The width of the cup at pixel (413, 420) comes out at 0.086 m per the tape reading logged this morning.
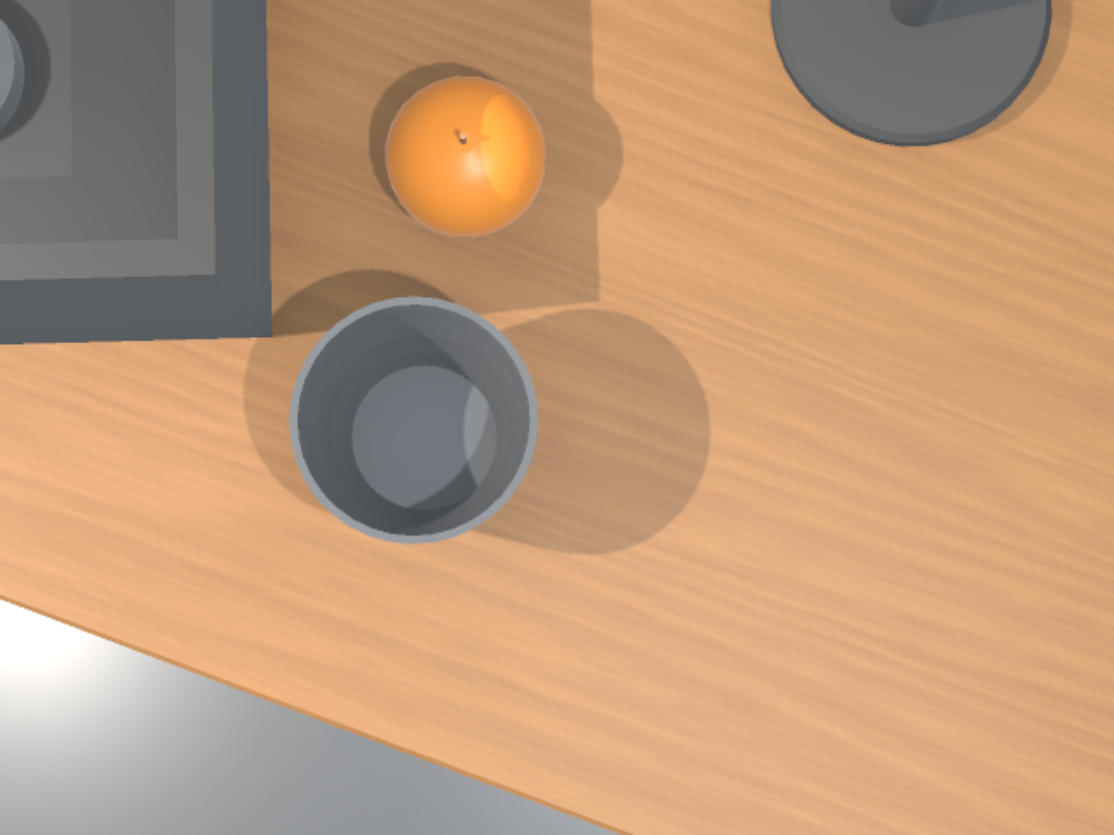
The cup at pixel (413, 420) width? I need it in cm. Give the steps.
Actual size = 8.6 cm (your figure)
So the width is 8.6 cm.
